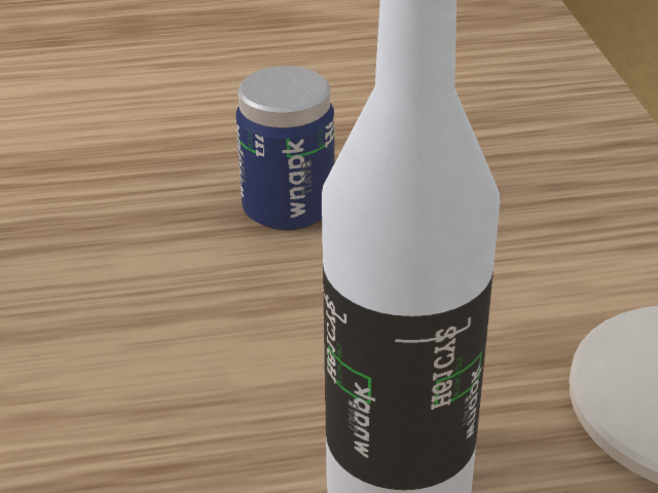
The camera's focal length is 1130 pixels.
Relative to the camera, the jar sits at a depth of 726 millimeters.
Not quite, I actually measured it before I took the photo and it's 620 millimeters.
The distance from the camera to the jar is 620 millimeters.
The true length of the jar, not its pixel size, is 94 millimeters.
